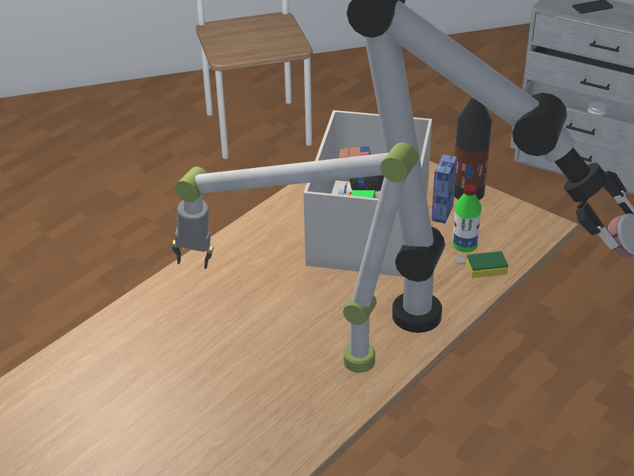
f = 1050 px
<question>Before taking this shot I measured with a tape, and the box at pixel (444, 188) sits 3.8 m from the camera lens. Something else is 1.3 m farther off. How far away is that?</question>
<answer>5.1 m</answer>
